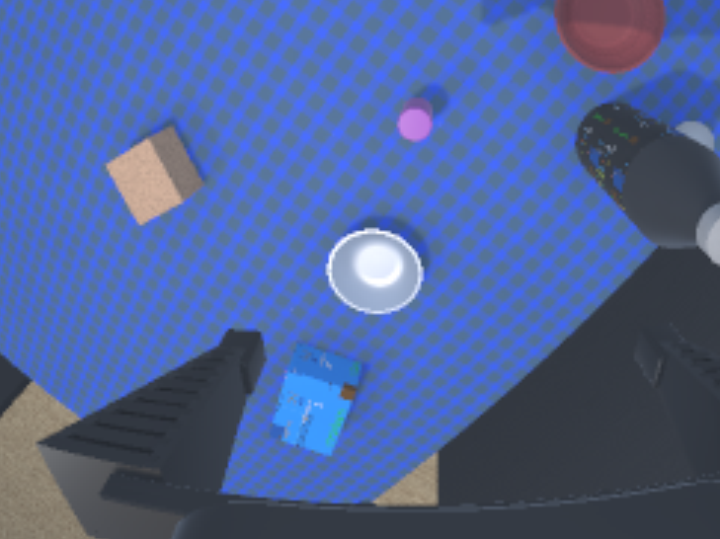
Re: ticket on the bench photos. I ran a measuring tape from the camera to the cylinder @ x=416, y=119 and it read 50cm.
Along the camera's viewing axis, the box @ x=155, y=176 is 58cm out.
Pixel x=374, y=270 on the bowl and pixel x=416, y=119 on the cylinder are 22cm apart.
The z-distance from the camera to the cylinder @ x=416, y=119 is 50cm.
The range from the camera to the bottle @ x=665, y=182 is 35cm.
